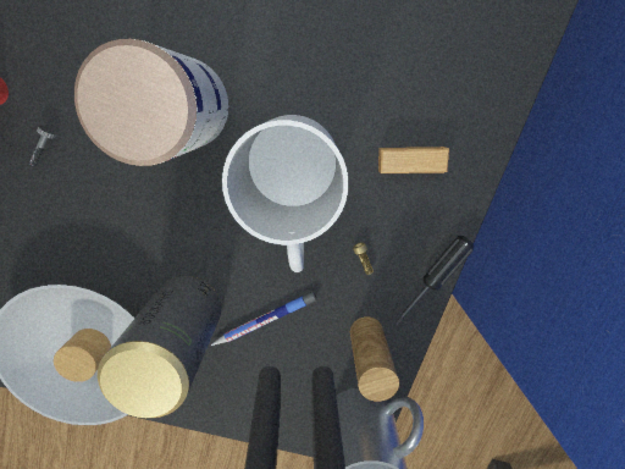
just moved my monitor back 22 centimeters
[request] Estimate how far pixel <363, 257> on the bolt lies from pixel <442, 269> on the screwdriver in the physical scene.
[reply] 7.3 centimeters
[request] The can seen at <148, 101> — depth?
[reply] 24.7 centimeters
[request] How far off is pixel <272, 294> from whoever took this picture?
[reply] 40.8 centimeters
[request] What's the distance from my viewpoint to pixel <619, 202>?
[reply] 65.8 centimeters
